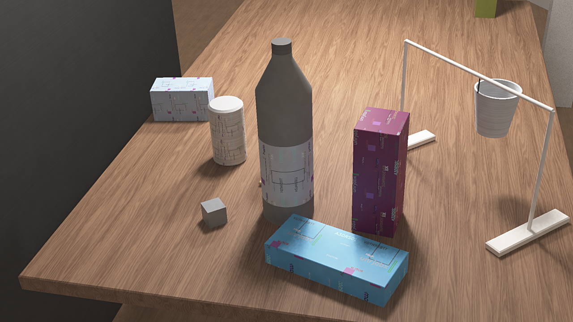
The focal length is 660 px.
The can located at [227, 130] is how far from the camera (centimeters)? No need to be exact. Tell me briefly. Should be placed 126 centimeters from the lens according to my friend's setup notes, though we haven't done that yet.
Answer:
Maybe 122 centimeters.
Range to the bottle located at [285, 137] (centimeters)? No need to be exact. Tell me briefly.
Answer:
It's about 101 centimeters away.
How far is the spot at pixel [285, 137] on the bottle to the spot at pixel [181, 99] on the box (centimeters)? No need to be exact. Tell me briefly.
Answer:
I'd say 45 centimeters.
